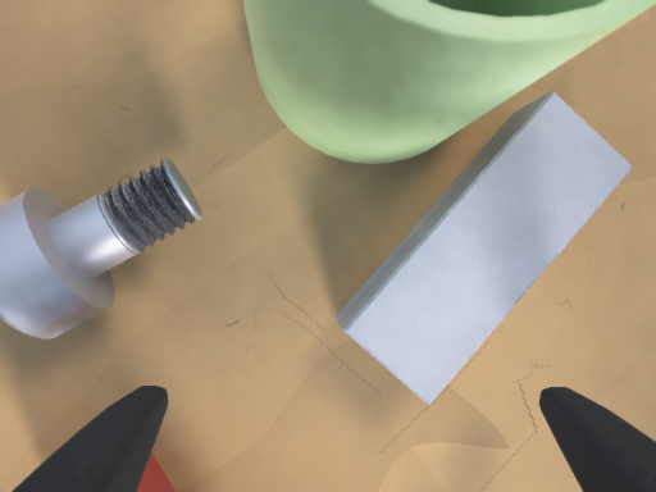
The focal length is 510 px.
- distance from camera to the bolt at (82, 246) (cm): 13.3
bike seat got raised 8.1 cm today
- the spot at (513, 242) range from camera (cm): 14.4
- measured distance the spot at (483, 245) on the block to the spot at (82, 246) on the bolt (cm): 10.8
